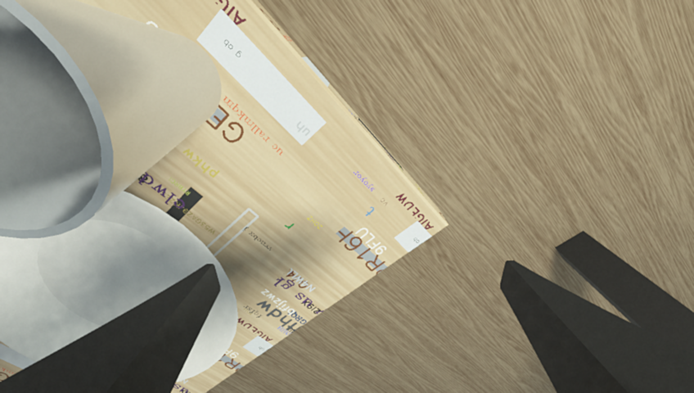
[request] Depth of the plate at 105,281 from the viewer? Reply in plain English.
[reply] 22.7 cm from the camera.
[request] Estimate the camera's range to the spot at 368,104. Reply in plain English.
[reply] The spot at 368,104 sits about 94.8 cm away.
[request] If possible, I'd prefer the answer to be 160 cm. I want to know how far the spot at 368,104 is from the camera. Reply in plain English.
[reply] I'd estimate 94.8 cm.
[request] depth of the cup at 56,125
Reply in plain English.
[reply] Approximately 12.4 cm.
